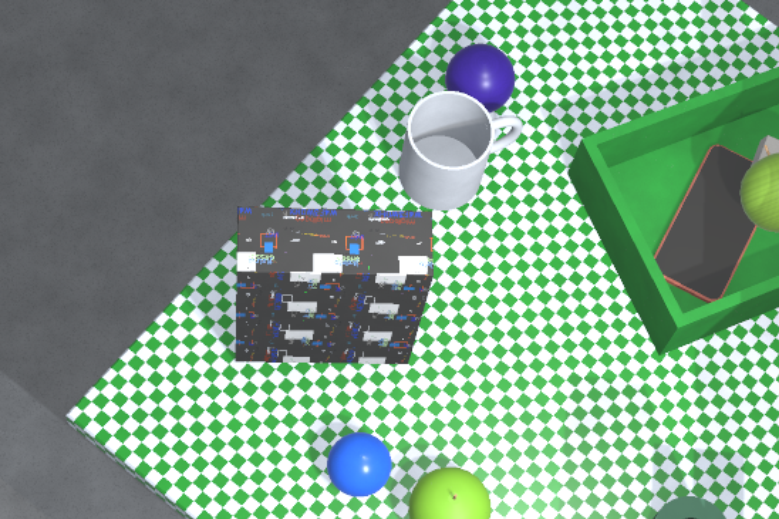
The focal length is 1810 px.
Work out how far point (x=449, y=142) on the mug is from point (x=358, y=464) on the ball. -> 35 centimetres.
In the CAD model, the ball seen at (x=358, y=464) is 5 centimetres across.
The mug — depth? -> 164 centimetres.
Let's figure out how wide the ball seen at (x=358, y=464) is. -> 5 centimetres.
